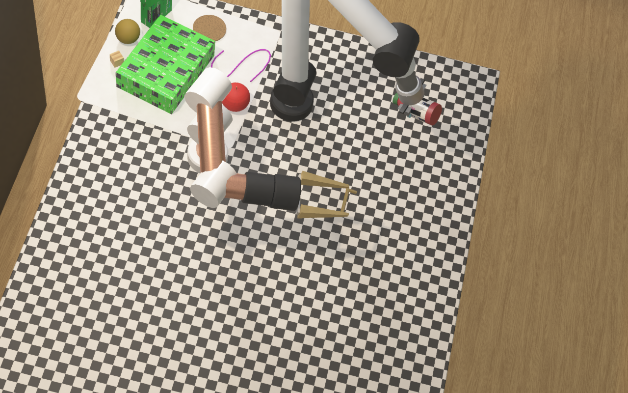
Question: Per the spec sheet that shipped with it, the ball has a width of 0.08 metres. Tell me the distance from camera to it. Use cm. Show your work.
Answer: Actual span ≈ 8.0 cm (from the question)
Edges: (116, 36), (138, 26)
Span in the image = √((138 - 116)² + (36 - 26)²) = 24 px
Focal length ≈ 1200 px
Depth = focal length · actual span / span in the image = 1200 · 8.0 / 24 = 400.0 cm
